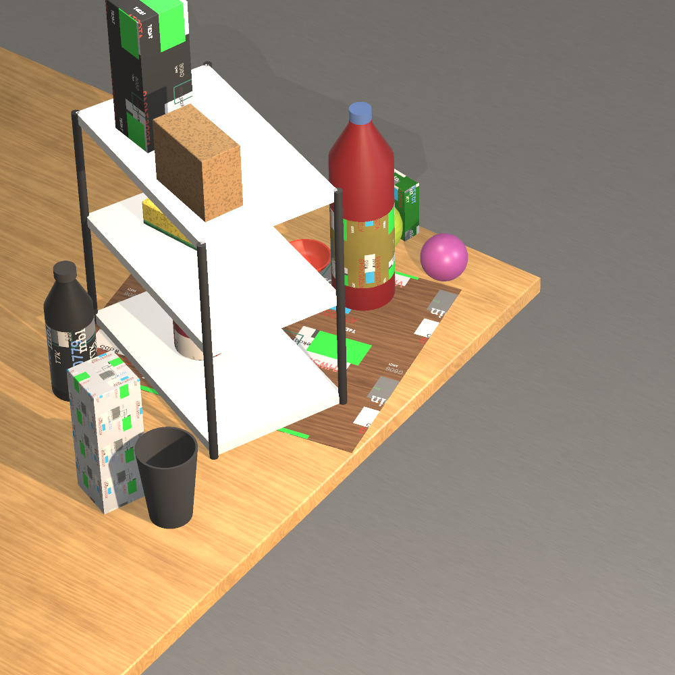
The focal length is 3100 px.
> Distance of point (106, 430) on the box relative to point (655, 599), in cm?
About 127cm
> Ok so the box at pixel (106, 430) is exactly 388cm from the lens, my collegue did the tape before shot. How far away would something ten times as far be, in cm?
3880cm
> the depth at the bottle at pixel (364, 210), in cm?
About 415cm
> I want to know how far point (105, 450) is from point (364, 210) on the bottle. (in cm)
About 52cm
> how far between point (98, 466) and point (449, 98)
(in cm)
About 210cm
